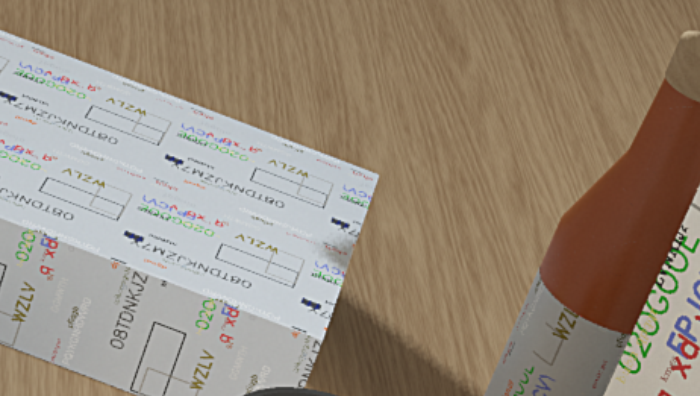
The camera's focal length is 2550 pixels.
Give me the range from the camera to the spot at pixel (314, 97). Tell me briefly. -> 54.8 inches.
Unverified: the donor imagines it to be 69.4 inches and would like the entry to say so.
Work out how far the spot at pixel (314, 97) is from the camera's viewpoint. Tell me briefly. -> It's about 54.8 inches away.
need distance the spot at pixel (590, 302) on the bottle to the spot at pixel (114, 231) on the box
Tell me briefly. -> The distance is about 8.1 inches.
